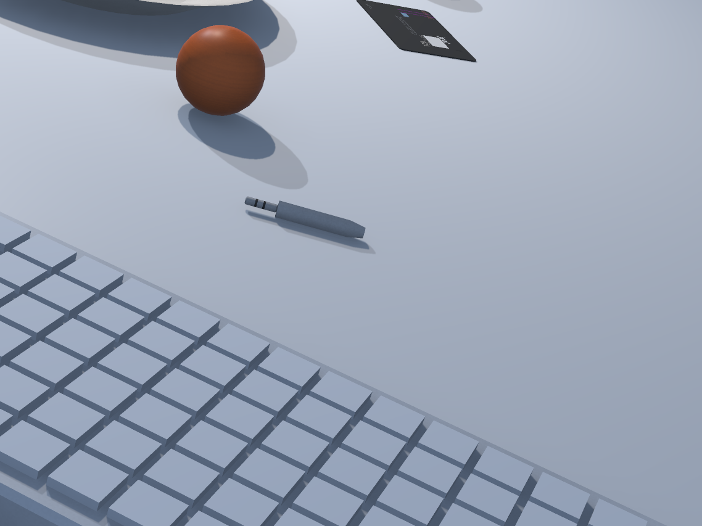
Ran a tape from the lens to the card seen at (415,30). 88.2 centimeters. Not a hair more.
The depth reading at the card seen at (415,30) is 88.2 centimeters.
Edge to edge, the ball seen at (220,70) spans 4.2 centimeters.
